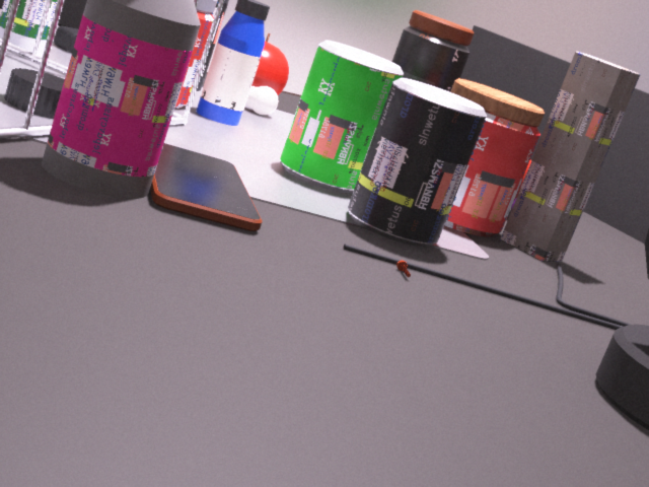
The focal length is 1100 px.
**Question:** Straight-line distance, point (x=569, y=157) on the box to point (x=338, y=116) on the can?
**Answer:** 0.197m

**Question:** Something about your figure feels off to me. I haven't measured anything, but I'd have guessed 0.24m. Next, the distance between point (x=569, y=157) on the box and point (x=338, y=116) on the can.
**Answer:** 0.197m

